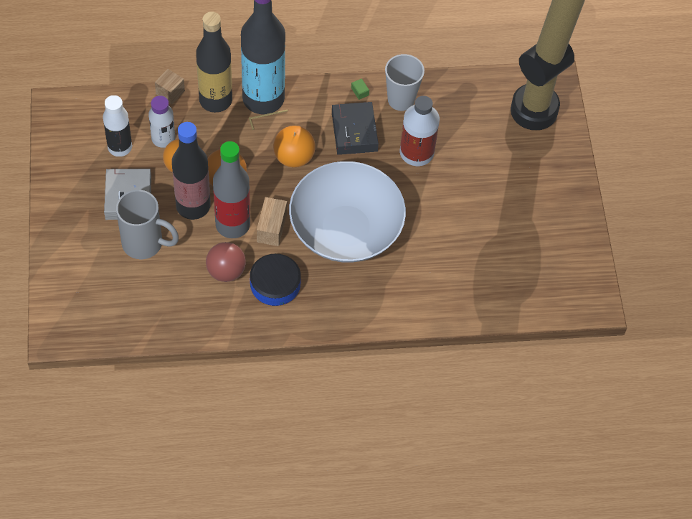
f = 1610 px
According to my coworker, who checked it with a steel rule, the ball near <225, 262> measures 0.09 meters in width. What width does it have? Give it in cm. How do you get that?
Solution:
Actual span ≈ 9.0 cm (from the question)
Answer: 9.0 cm
